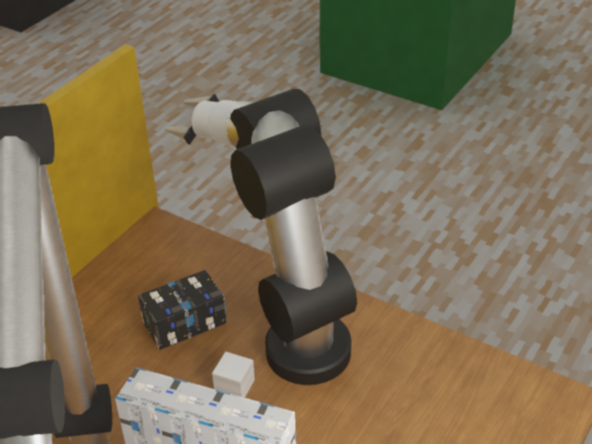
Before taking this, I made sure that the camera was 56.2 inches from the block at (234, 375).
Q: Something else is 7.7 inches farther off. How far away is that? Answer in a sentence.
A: That would be 63.9 inches.
